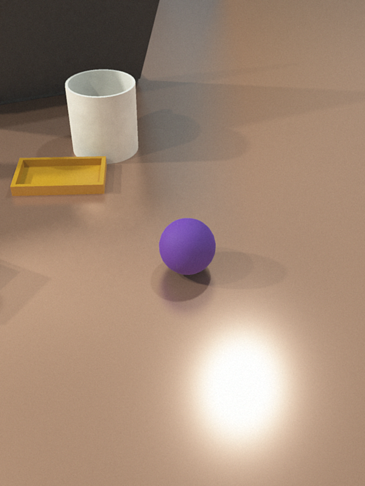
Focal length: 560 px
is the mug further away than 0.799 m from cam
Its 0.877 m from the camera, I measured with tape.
Yes
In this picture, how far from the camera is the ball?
Around 0.672 m
